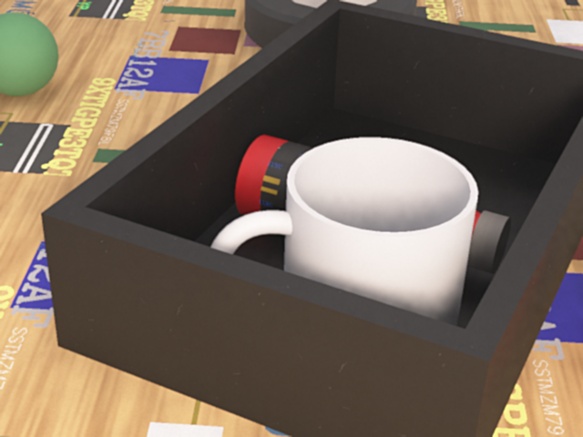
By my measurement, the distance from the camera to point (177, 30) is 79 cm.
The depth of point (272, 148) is 53.2 cm.
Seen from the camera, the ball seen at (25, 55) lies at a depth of 64.8 cm.
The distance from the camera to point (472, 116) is 63.2 cm.
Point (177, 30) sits 79 cm from the camera.
